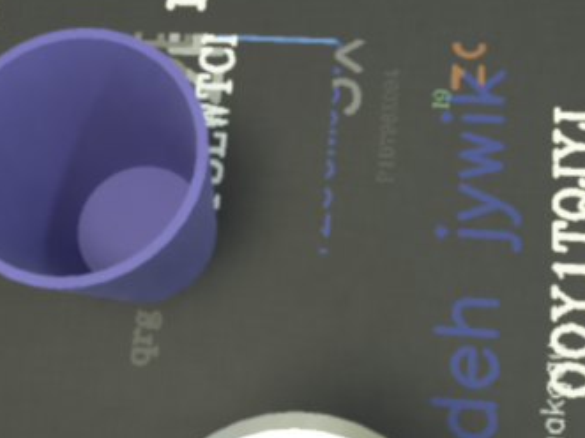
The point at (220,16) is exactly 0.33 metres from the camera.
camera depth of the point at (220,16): 0.33 metres
